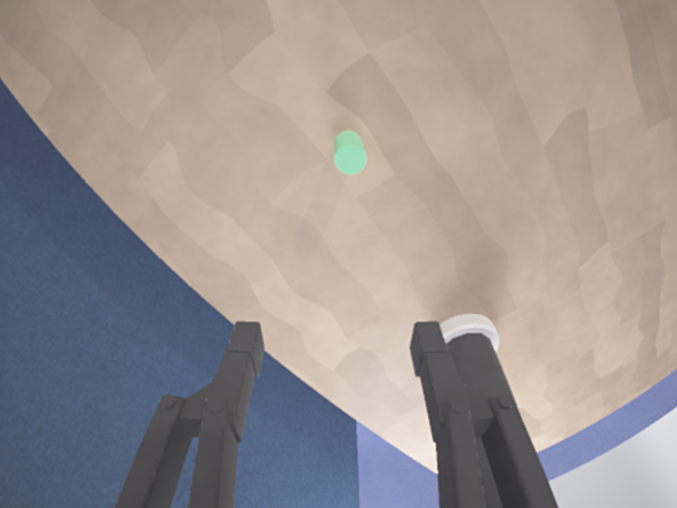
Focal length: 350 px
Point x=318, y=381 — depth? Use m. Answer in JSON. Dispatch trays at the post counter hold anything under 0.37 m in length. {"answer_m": 0.438}
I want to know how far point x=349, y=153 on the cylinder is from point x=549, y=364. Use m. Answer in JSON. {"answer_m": 0.439}
